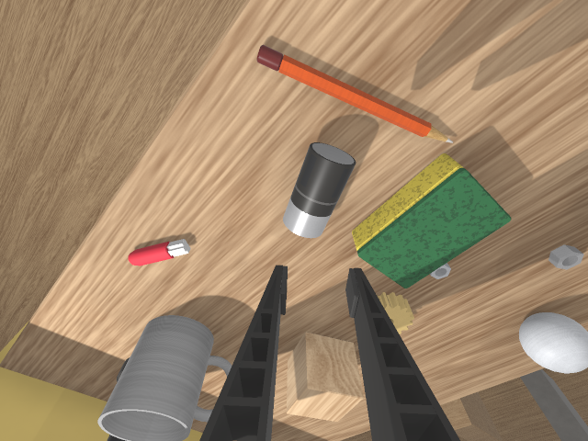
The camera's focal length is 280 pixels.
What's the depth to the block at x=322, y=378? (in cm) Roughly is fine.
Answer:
28 centimeters
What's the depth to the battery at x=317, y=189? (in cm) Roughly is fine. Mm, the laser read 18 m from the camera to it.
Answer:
About 18 centimeters, going by the photo. Is 18 m a typo?
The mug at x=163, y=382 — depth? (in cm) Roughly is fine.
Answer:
25 centimeters
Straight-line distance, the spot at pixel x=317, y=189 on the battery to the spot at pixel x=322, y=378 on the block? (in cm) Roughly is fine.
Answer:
21 centimeters
